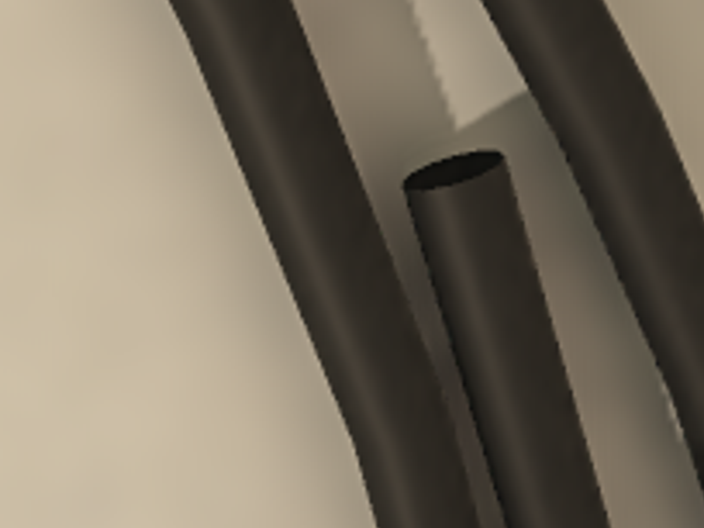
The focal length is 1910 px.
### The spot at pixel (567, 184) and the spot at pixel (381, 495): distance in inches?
Approximately 0.9 inches

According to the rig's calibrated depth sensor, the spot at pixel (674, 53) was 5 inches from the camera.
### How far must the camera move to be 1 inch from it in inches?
4 inches

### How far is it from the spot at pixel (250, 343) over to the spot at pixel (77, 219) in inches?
Approximately 0.5 inches

